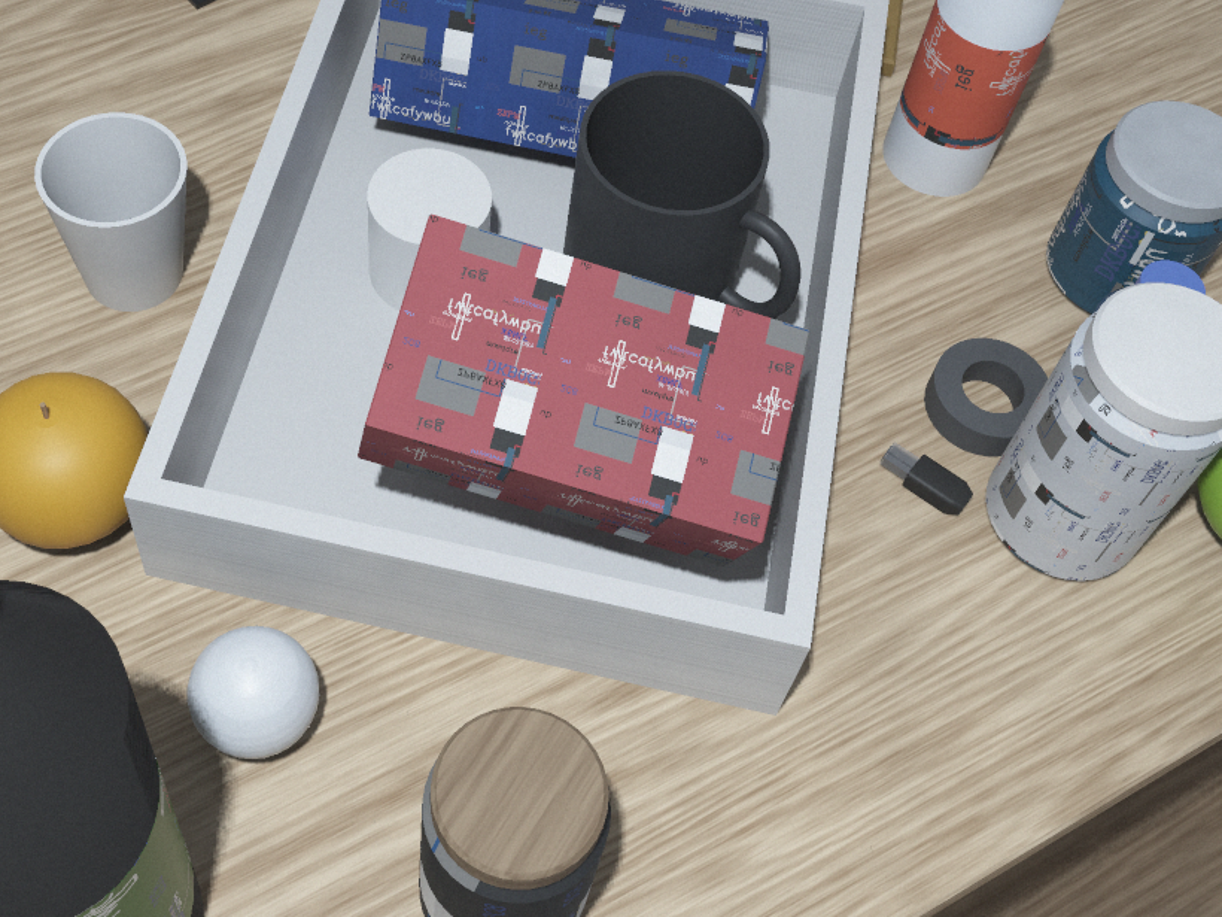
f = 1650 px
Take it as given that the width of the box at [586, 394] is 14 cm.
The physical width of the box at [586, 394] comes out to 14 cm.
